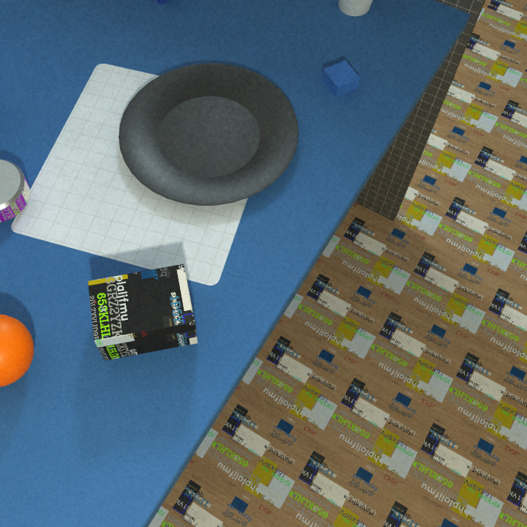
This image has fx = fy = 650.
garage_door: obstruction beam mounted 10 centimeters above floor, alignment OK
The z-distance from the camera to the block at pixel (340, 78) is 94.1 centimeters.
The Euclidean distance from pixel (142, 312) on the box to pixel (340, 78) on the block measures 46.5 centimeters.
